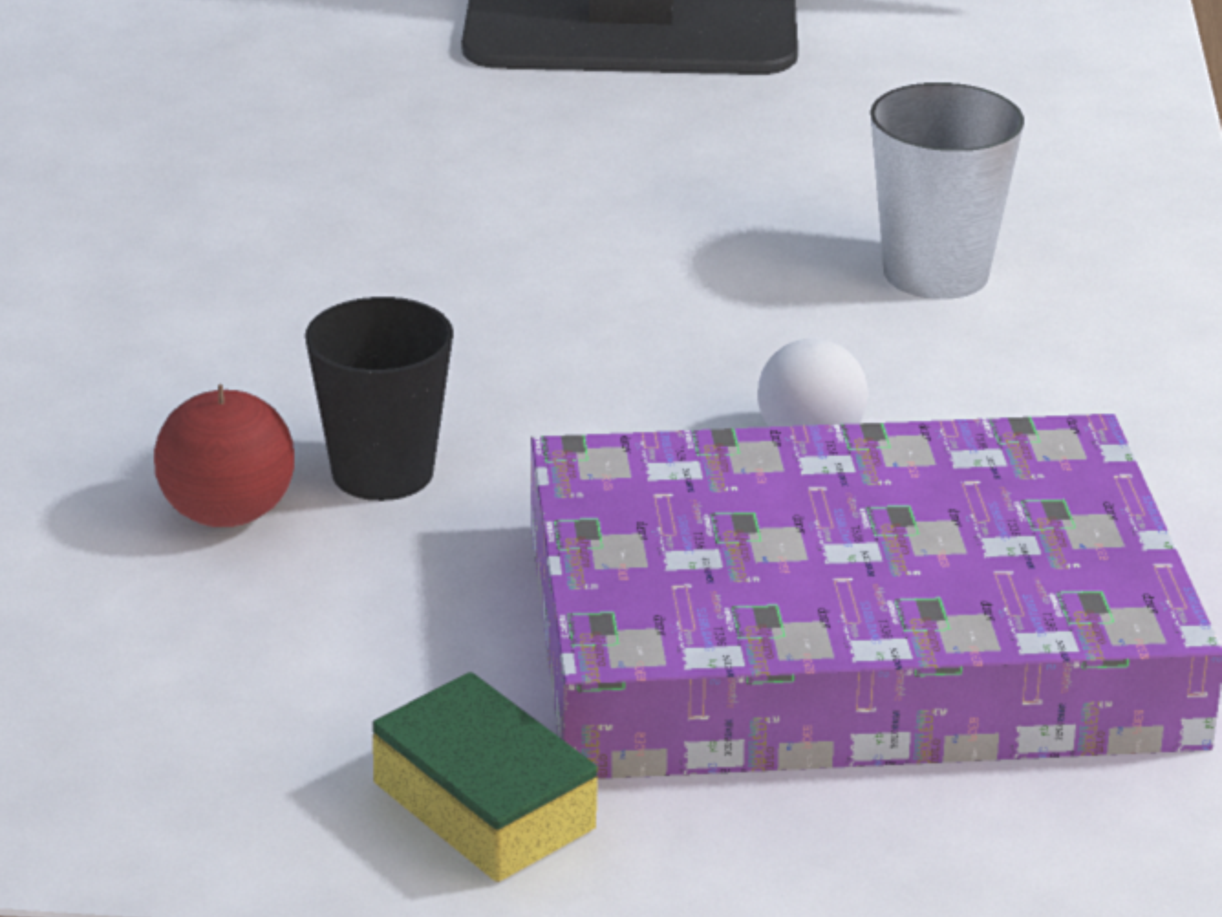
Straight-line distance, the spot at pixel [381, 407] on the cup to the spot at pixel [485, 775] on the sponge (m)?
As the crow flies, the spot at pixel [381, 407] on the cup to the spot at pixel [485, 775] on the sponge is 0.26 m.
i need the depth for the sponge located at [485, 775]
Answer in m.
The sponge located at [485, 775] sits 1.29 m from the camera.
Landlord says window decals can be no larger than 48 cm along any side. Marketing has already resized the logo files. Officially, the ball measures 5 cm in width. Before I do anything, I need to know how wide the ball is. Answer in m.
The width across the ball works out to 0.05 m.
